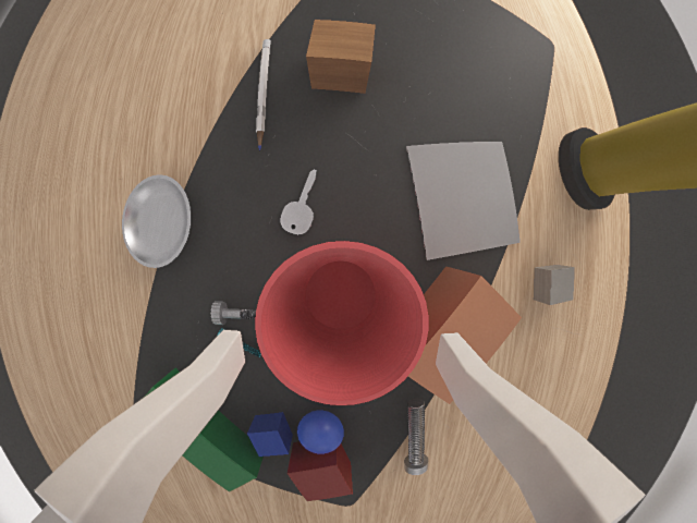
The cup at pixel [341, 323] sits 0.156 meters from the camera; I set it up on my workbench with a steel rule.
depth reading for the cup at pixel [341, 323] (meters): 0.156
